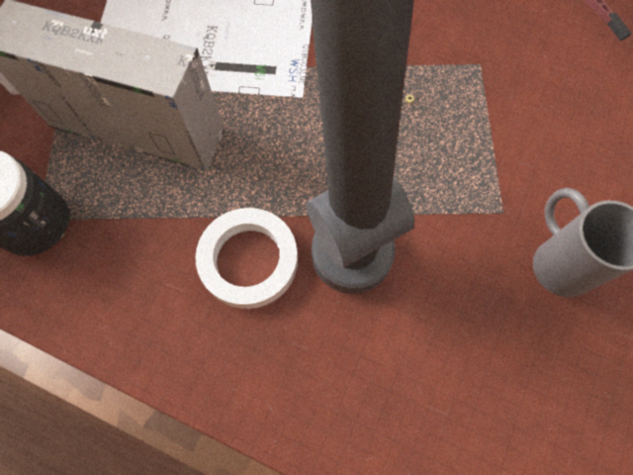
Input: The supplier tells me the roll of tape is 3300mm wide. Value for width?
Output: About 112mm, going by the photo. Is 3300mm a typo?
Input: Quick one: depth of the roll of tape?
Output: 574mm
